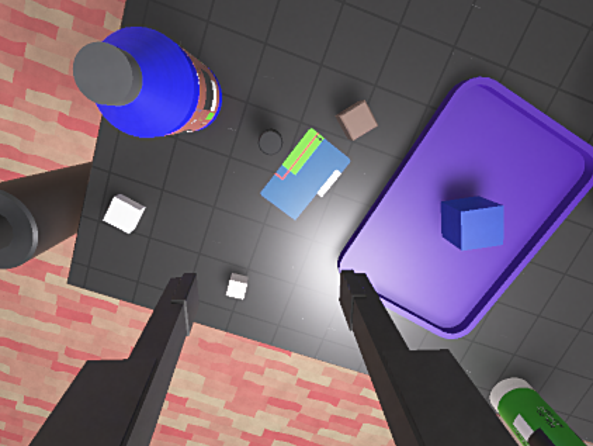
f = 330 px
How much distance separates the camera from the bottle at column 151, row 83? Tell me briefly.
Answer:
I'd estimate 17.7 cm.
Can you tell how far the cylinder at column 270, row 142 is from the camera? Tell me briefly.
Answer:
Its depth is about 29.1 cm.
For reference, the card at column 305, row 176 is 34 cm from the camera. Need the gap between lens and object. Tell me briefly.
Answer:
34 cm from the camera.
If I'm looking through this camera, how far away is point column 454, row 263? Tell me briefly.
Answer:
The camera is 37.9 cm from point column 454, row 263.
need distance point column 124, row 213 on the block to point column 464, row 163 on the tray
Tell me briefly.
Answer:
35.4 cm
